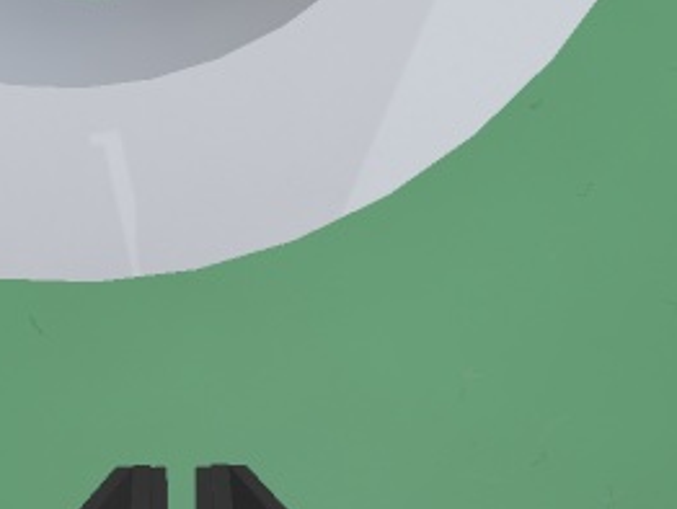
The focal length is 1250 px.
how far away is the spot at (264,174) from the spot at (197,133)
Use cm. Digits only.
0.8
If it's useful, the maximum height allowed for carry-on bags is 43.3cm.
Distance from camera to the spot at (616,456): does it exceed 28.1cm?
no
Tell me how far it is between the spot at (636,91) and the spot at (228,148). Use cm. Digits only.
7.5
